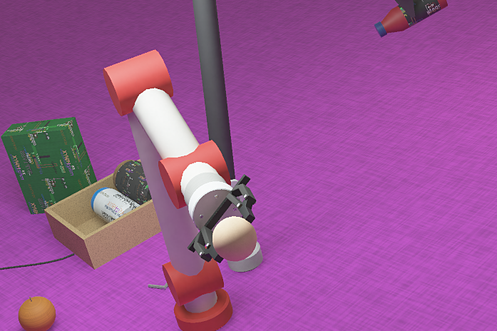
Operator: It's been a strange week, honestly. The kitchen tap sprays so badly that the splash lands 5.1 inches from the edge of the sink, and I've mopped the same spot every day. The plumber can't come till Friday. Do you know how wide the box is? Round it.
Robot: 7 inches.
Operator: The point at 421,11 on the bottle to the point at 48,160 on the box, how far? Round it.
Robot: 35 inches.
